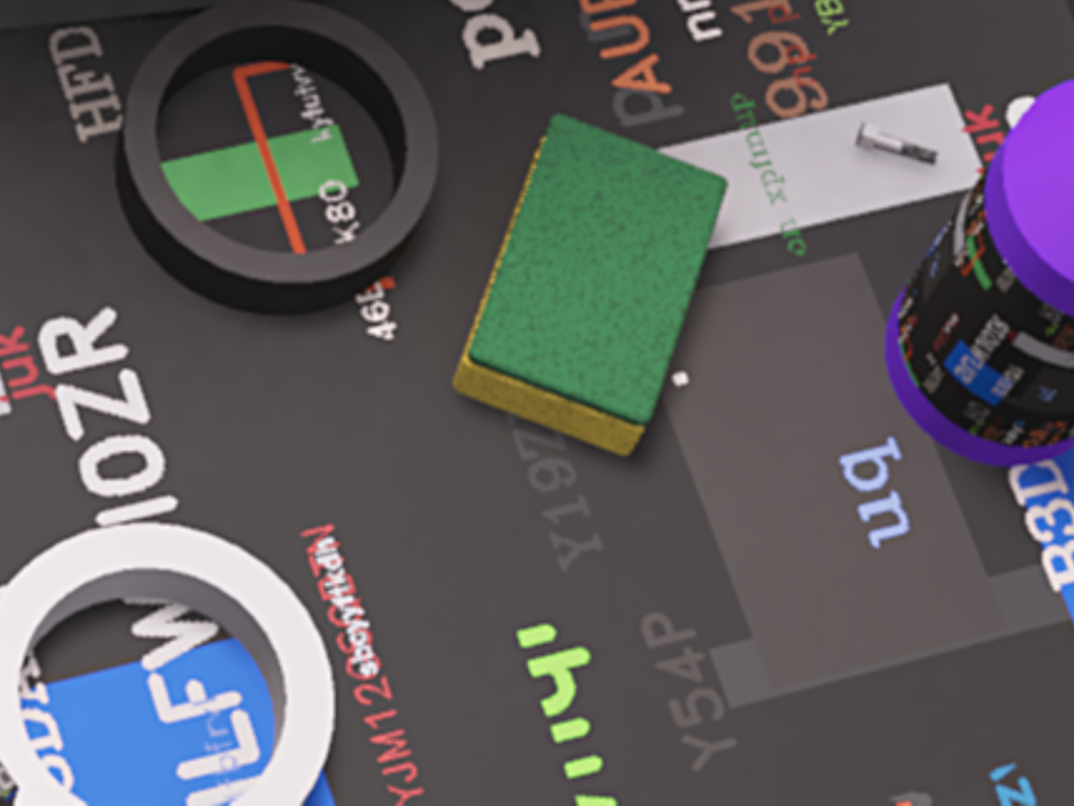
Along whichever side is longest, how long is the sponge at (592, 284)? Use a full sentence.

The true length of the sponge at (592, 284), not its pixel size, is 0.09 m.

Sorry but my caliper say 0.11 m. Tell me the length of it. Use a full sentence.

The longest visible dimension of the sponge at (592, 284) is 0.11 m.

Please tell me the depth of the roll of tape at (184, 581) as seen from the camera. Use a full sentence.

The distance from the camera to the roll of tape at (184, 581) is 1.54 m.

